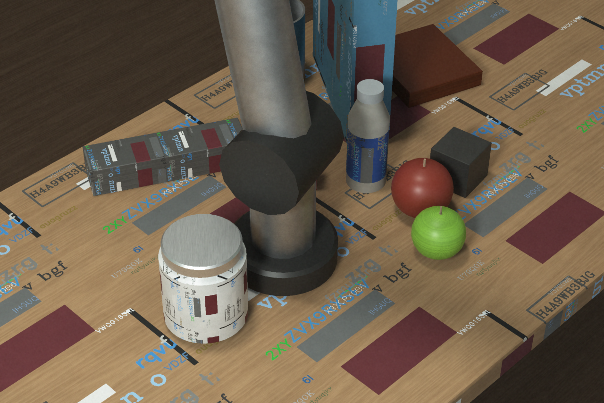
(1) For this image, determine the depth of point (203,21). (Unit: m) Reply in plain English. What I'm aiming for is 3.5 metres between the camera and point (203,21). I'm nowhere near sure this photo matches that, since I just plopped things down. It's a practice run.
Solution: About 3.29 metres from the camera.
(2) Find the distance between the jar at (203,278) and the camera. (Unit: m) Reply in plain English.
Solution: Looks like 1.29 metres.
